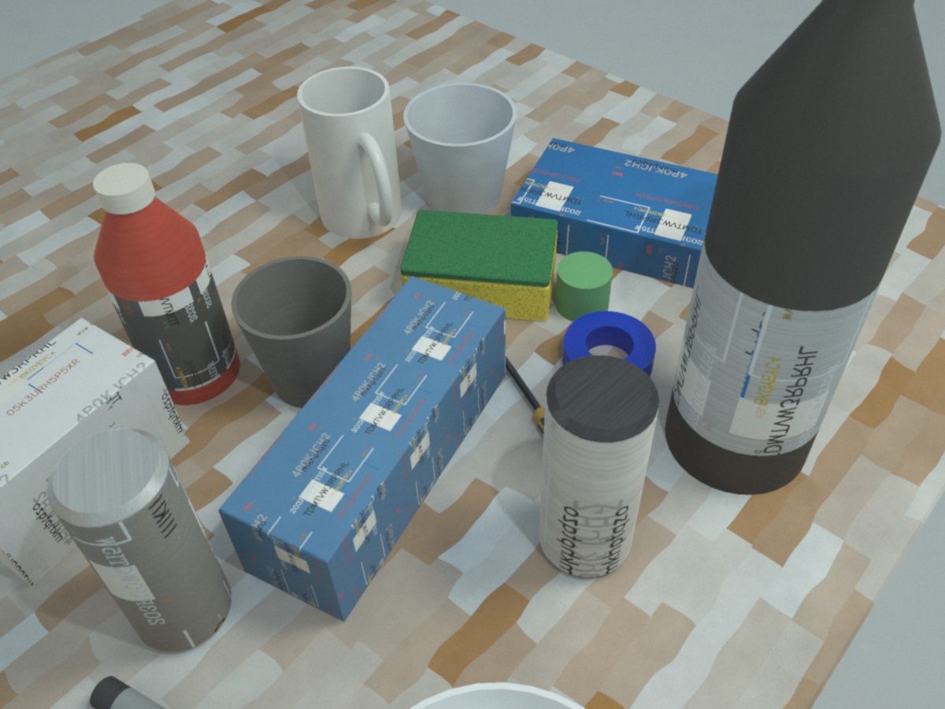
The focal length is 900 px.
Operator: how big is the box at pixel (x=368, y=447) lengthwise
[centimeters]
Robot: close to 20.7 cm
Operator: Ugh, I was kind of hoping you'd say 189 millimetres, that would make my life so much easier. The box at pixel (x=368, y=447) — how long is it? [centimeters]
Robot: 20.7 cm, roughly.
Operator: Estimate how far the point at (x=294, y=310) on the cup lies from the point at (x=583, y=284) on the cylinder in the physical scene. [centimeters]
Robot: ~19.6 cm
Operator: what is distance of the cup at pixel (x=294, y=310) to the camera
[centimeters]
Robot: The depth is 59.9 cm.
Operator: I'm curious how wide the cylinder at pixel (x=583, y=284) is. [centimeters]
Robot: That'd be about 3.7 cm.
